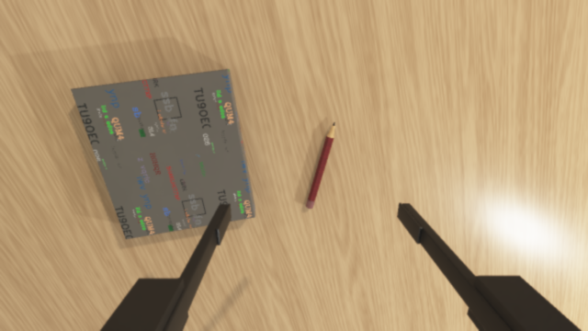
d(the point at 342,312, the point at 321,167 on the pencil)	19.6 cm
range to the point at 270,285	32.4 cm
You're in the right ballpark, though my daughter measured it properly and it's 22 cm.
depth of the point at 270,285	22 cm
